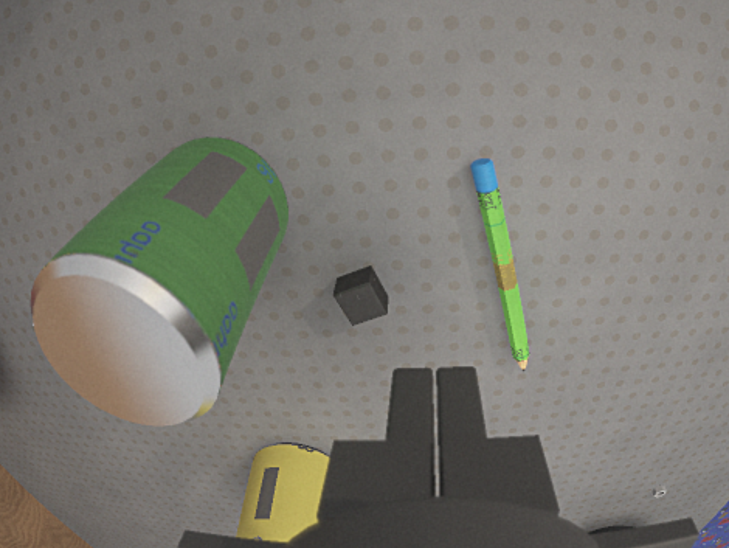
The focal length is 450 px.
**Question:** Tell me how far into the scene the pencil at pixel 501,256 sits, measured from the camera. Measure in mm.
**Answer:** 214 mm

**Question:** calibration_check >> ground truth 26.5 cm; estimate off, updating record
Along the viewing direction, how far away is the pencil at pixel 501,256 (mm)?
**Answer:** 265 mm

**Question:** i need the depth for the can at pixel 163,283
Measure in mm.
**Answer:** 147 mm

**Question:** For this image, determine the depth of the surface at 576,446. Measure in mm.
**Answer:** 388 mm

